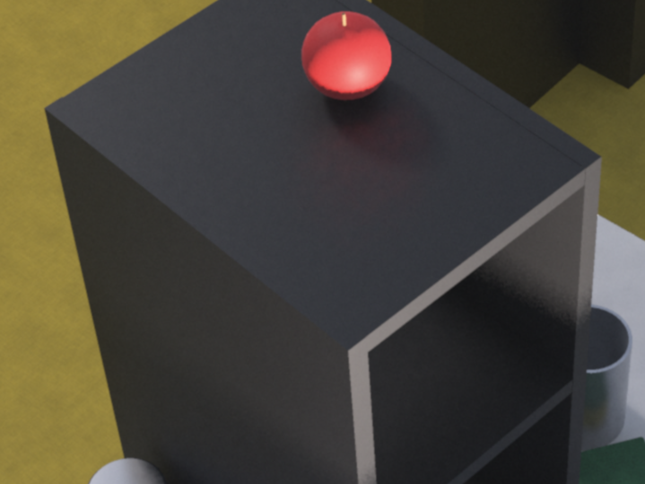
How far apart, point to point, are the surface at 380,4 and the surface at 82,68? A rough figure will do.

Roughly 0.7 m in a straight line.

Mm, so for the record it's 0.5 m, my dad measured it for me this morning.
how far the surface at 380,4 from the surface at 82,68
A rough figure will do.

Straight line: 0.5 m.

